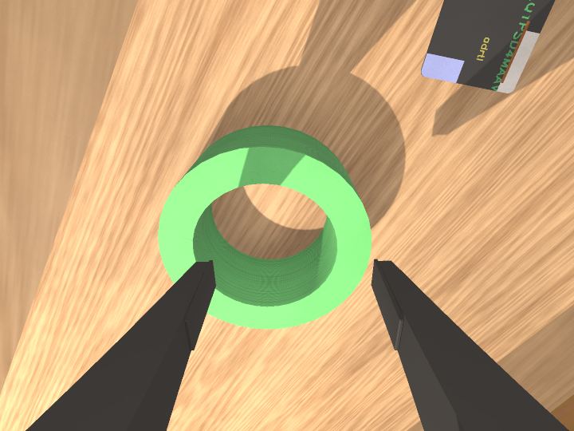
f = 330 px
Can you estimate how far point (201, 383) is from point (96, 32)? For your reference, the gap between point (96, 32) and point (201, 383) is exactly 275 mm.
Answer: 275 mm.
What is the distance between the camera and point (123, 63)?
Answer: 175 mm.
